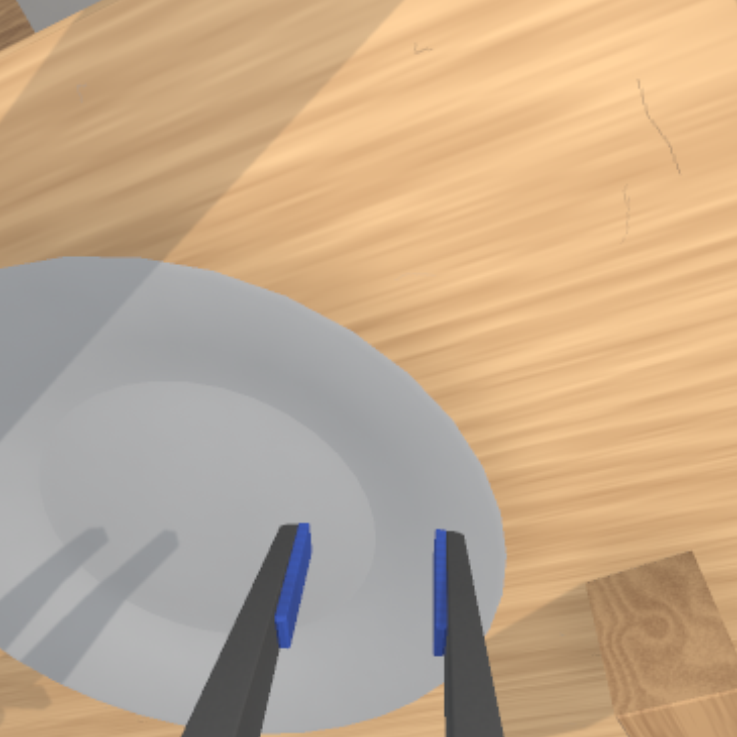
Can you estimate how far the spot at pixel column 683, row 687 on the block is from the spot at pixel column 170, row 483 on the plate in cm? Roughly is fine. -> 21cm
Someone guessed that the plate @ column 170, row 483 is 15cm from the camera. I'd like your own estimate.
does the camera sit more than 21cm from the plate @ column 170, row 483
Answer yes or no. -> Yes
